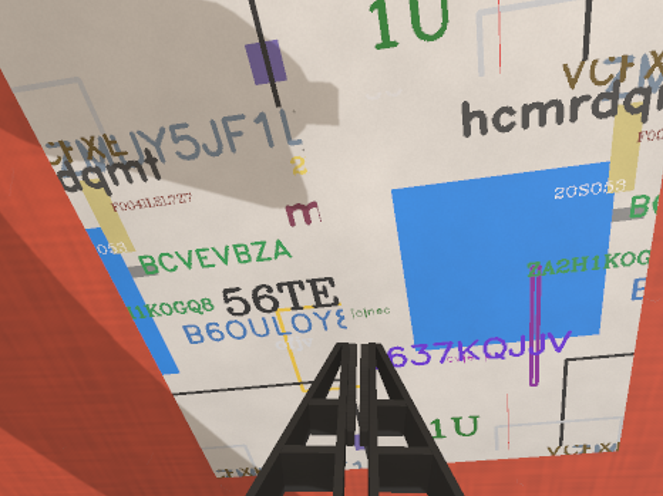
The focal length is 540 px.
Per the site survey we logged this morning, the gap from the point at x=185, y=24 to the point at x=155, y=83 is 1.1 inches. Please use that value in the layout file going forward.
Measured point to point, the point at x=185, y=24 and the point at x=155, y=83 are 1.1 inches apart.
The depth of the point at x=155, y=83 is 9.1 inches.
